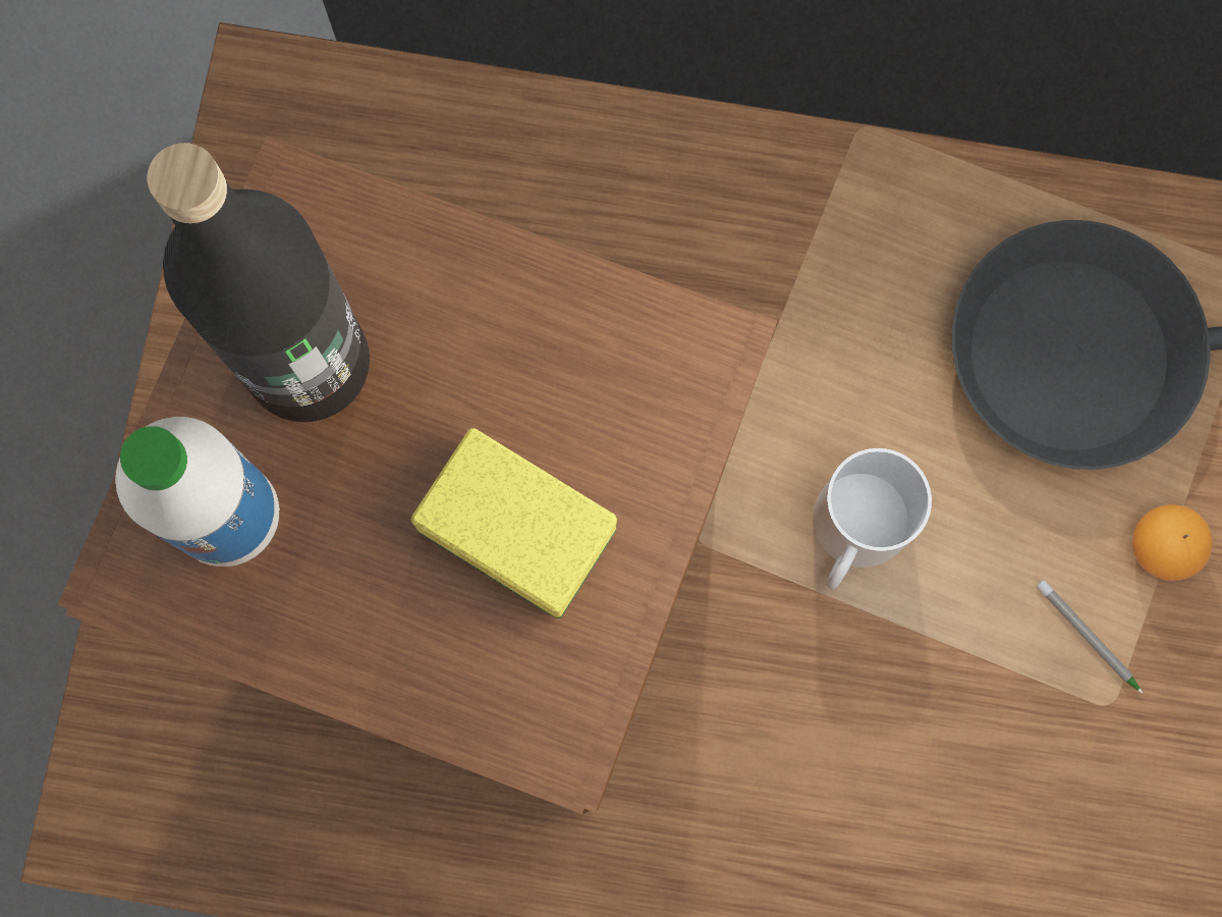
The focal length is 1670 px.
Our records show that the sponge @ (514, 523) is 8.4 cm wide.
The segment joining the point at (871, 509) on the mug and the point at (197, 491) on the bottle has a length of 106.8 cm.
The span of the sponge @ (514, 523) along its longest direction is 12.9 cm.
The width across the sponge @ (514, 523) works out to 8.4 cm.
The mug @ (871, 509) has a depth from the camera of 197.8 cm.
